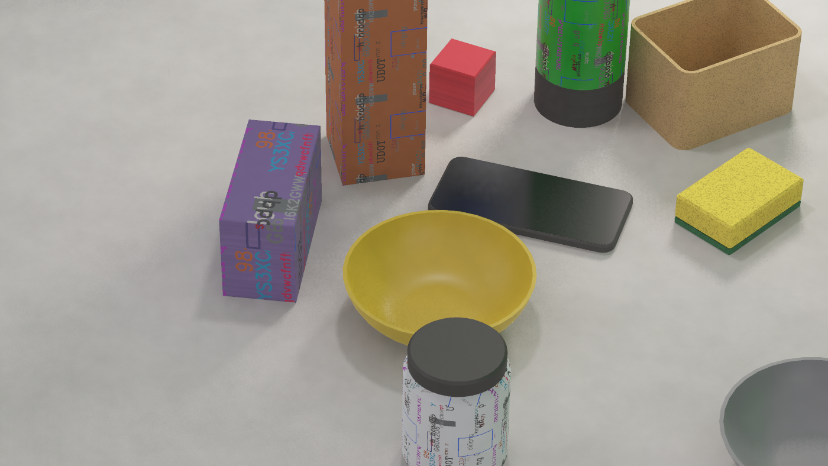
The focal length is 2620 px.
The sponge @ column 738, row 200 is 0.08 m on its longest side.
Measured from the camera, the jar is 1.53 m away.
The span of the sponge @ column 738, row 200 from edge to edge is 0.05 m.
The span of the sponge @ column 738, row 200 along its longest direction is 0.08 m.
